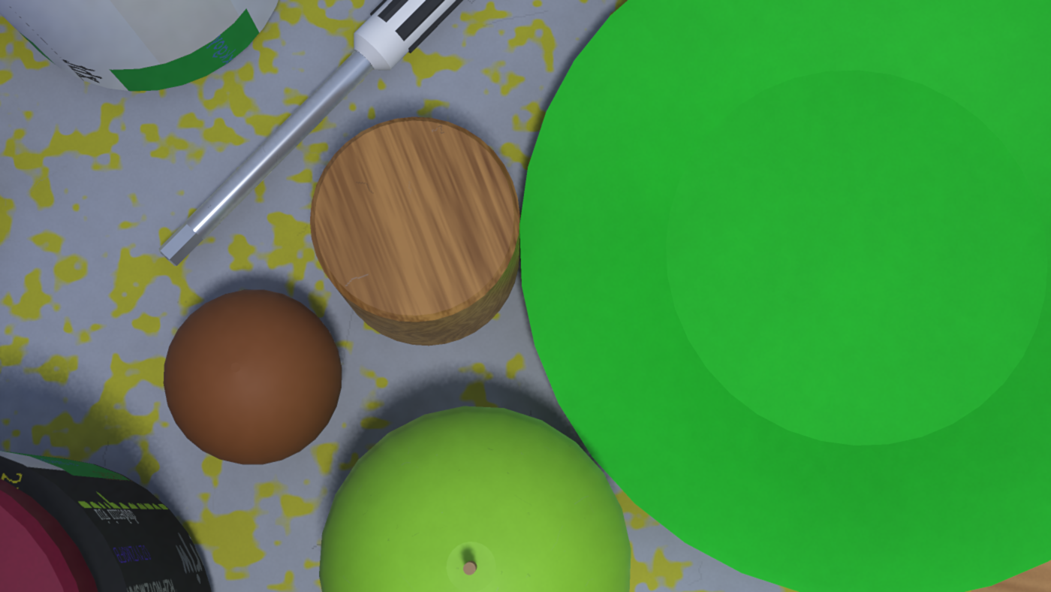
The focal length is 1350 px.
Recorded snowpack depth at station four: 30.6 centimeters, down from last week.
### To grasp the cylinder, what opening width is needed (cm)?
4.8 centimeters

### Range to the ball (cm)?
31 centimeters

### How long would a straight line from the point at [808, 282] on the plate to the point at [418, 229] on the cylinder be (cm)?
10.8 centimeters

